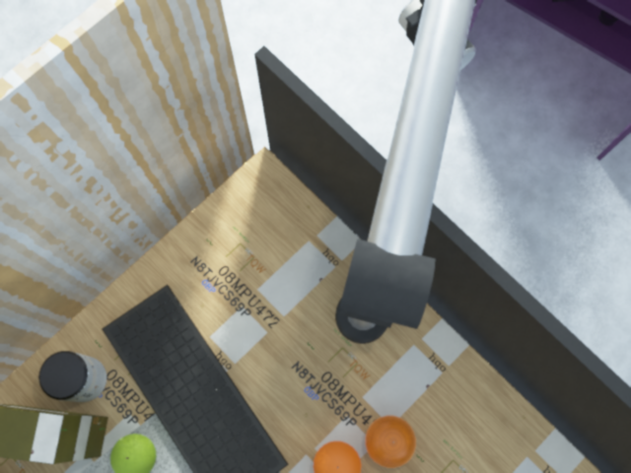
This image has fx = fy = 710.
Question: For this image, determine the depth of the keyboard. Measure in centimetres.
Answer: 115.1 centimetres

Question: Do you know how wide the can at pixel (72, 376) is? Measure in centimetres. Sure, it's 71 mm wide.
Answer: 7.1 centimetres

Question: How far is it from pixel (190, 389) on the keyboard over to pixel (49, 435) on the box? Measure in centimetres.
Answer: 25.9 centimetres

